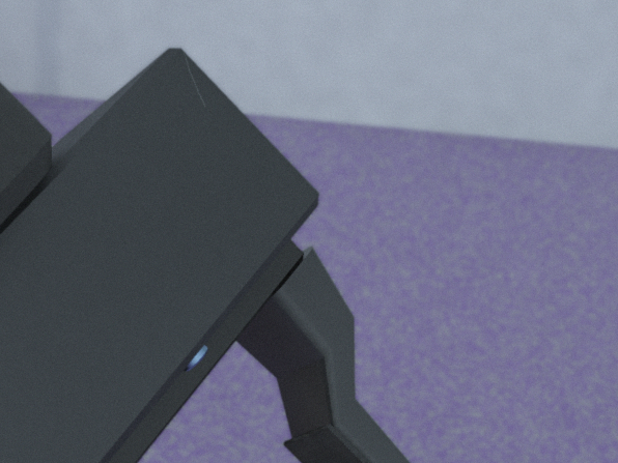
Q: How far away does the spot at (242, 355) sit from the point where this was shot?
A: Approx. 2.137 meters.
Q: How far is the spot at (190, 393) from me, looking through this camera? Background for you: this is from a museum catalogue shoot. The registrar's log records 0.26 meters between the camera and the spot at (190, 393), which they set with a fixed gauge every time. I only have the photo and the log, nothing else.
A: 0.26 meters.
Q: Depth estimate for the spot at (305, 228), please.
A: Approx. 2.506 meters.
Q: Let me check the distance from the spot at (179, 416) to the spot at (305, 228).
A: Approx. 0.535 meters.
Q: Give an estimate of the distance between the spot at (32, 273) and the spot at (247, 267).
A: Approx. 0.034 meters.
